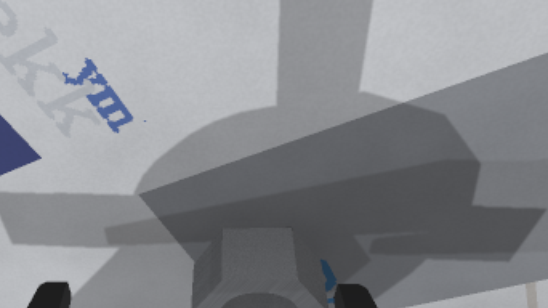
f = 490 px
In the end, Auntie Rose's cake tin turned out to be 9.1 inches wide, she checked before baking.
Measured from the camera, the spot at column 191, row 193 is 4.8 inches away.
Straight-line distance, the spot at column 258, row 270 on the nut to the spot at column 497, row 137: 2.4 inches.
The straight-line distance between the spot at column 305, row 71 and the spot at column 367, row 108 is 0.7 inches.
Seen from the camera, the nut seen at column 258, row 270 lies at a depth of 4.8 inches.
